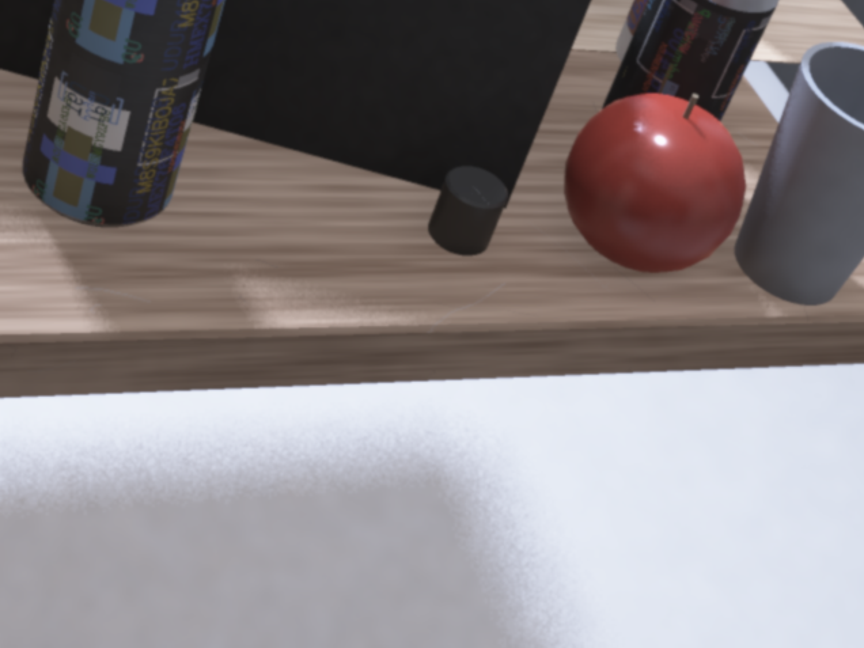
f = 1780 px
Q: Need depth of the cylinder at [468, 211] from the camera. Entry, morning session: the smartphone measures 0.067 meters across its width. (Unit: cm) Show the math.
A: Physical size ~ 2.3 cm
Edges: (438, 199), (496, 222)
Apparent size = sqrt((496 - 438)**2 + (222 - 199)**2) = 62 px
Distance = focal length * physical size / apparent size = 1780 * 2.3 / 62 = 66.0 cm
